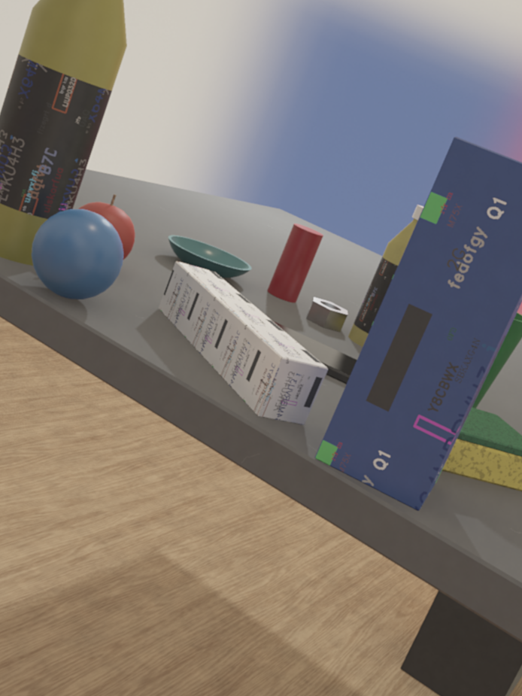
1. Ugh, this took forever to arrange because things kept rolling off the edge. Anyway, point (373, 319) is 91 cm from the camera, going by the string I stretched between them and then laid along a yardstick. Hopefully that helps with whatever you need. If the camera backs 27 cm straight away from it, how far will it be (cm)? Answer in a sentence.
That would be 118 cm.
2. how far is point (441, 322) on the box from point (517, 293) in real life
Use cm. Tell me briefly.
4.5 cm
